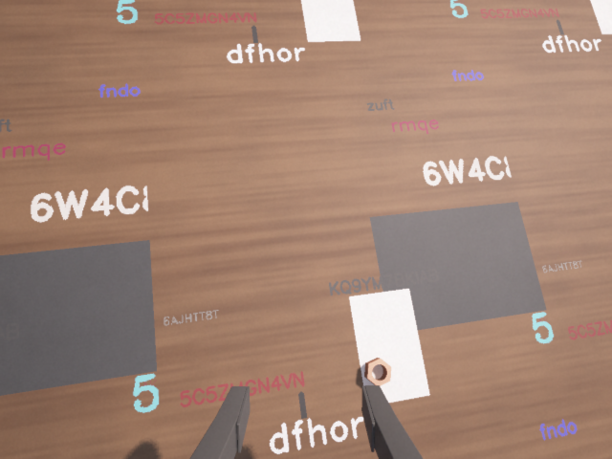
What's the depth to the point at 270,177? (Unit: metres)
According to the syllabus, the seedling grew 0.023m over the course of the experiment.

That's 0.237 m.

